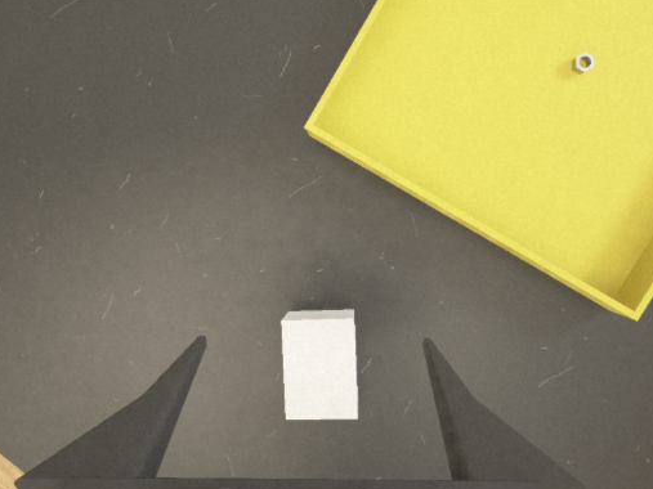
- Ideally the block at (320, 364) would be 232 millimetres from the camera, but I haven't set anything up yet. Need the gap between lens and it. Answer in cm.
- approximately 22.3 cm
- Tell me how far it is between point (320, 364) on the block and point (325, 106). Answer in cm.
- approximately 14.3 cm
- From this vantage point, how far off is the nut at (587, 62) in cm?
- approximately 21 cm
